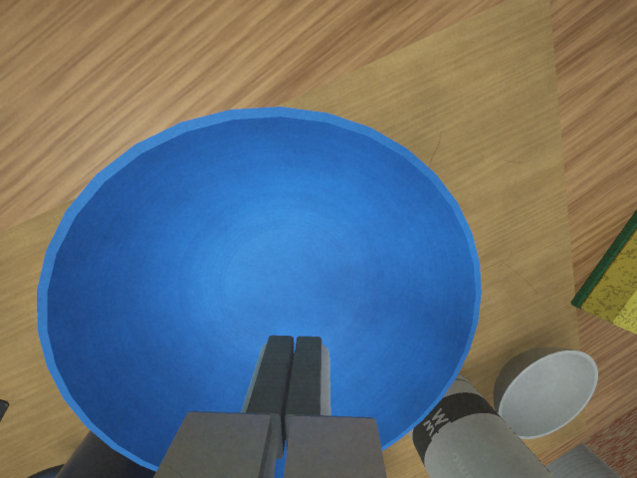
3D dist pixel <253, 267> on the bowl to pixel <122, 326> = 6.7 cm
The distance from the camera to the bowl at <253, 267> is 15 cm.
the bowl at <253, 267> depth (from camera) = 15 cm
